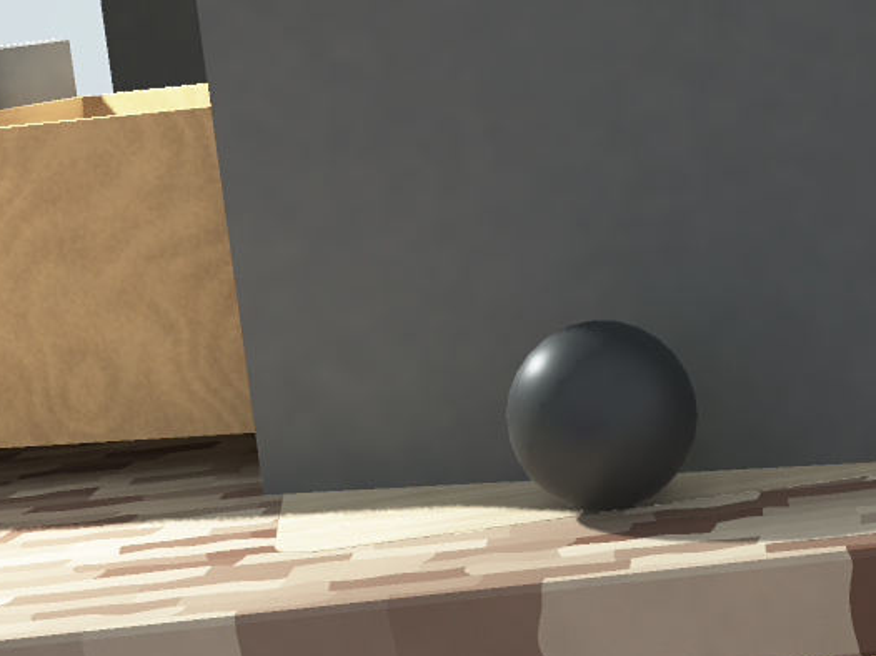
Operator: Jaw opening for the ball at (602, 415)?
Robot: 5.6 cm, roughly.
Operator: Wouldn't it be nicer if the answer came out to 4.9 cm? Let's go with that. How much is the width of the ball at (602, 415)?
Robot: 5.6 cm, roughly.
